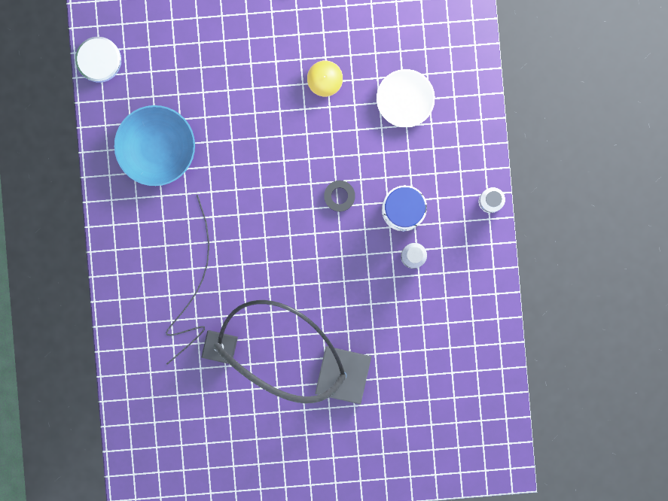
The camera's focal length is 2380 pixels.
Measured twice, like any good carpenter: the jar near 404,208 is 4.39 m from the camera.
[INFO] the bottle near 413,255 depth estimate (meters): 4.4
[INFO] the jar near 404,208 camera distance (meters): 4.39
